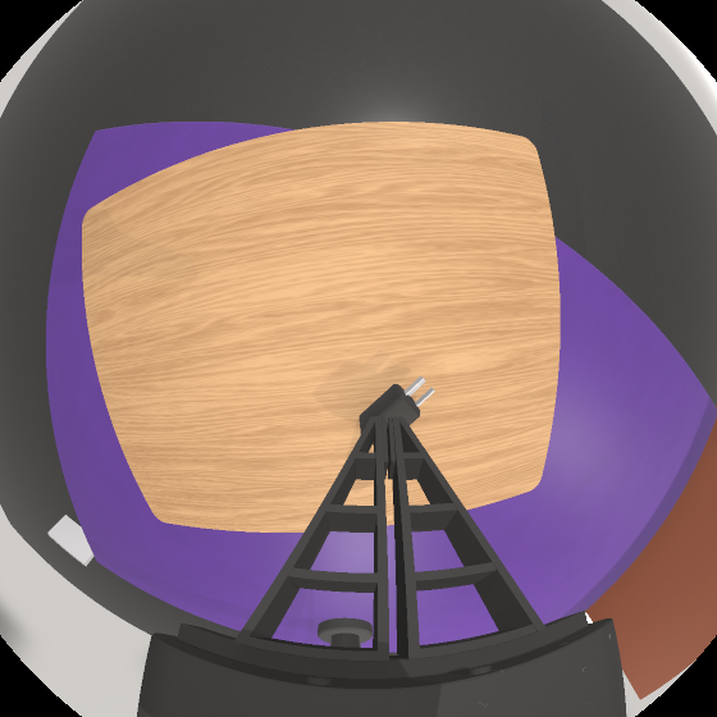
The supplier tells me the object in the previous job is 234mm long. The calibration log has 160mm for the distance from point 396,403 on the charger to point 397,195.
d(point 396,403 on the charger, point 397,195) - 160mm
